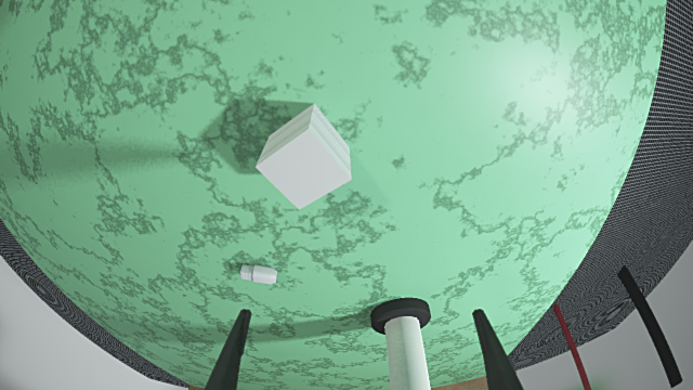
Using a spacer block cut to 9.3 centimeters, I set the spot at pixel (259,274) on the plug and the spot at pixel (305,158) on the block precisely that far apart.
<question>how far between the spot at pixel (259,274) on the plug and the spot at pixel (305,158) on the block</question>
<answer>You said it's 9.3 centimeters.</answer>
